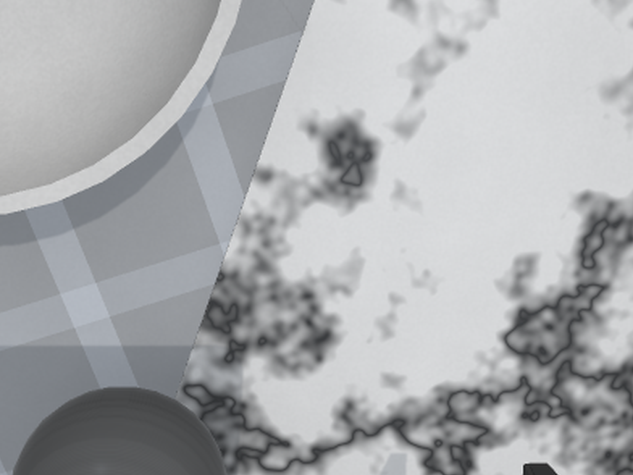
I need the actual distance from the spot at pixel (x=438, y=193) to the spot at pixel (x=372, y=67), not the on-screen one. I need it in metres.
0.027 m
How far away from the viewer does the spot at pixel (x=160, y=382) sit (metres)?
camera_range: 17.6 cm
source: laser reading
0.176 m
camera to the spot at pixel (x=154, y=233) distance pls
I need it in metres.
0.168 m
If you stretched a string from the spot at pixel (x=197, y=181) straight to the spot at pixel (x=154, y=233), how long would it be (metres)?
0.013 m
